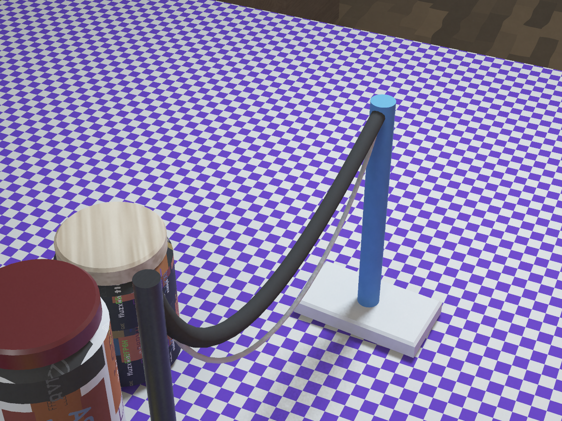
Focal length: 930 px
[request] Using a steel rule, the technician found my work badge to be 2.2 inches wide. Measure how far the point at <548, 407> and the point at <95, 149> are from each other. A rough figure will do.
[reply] 19 inches.
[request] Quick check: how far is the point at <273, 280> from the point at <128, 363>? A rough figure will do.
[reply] 6 inches.
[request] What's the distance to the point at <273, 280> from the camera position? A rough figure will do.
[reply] 21 inches.
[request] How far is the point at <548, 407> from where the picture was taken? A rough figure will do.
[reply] 25 inches.
